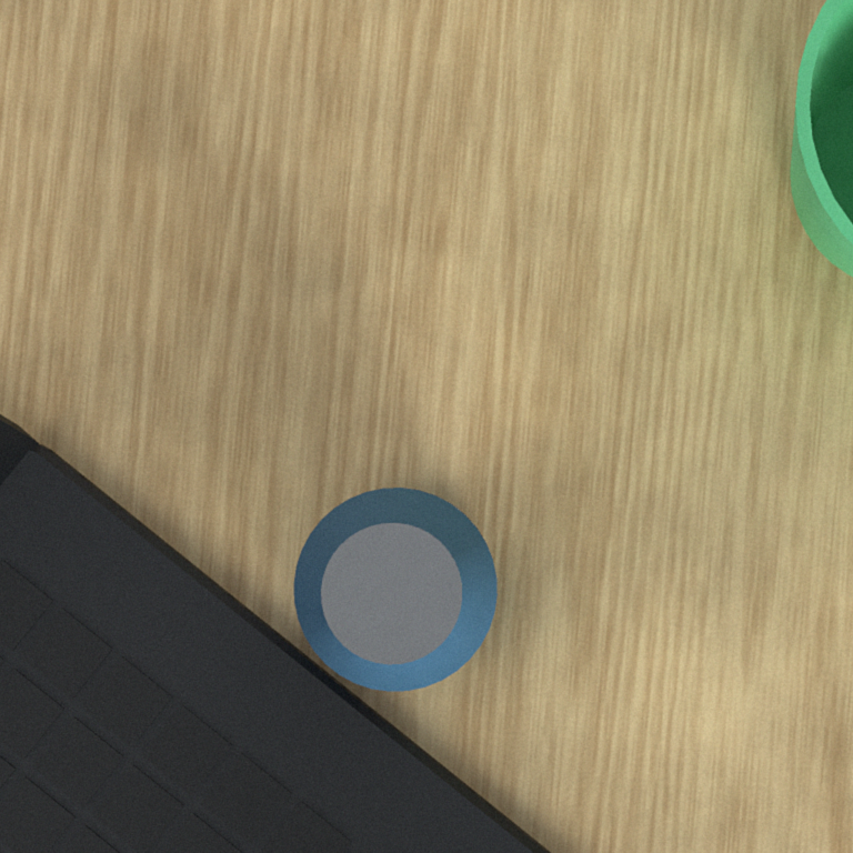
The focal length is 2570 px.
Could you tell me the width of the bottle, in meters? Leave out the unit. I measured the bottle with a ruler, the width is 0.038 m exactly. 0.038
